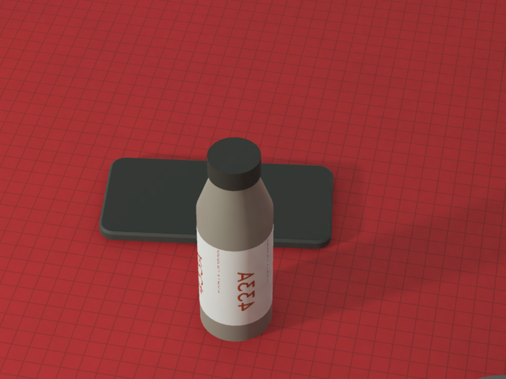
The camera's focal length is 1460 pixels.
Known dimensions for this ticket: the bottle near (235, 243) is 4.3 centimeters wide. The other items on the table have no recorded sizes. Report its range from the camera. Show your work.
Actual size ≈ 4.3 cm (given)
Edge pixels: (197, 239), (273, 239)
Size in pixels = 273 − 197 = 76 px
Distance from the camera = focal length × actual size / size in pixels = 1460 × 4.3 / 76 = 82.6 cm
